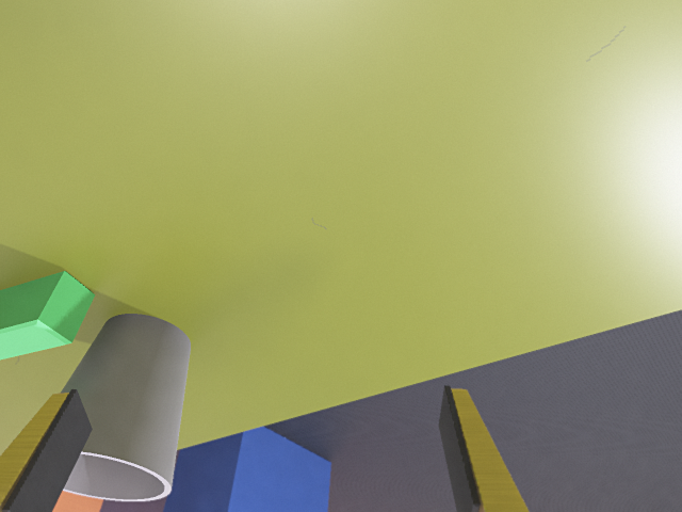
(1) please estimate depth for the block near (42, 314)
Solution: Roughly 9 in.
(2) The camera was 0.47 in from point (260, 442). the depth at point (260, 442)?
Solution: About 81.4 in, going by the photo. Is 0.47 in a typo?
